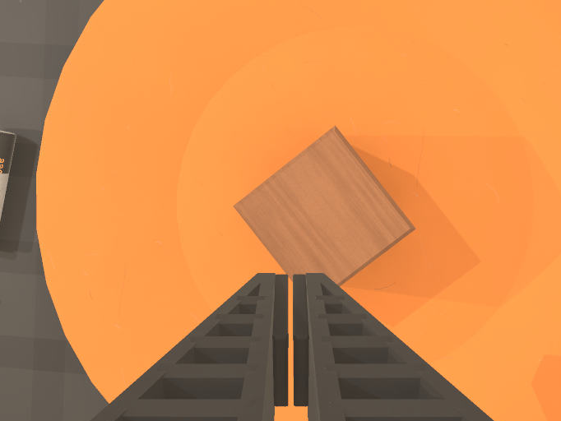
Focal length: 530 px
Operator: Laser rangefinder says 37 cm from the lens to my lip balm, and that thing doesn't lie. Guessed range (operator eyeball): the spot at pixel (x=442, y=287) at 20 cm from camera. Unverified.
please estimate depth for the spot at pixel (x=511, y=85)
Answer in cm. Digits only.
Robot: 20.5
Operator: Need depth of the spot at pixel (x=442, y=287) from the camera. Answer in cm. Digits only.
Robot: 21.3
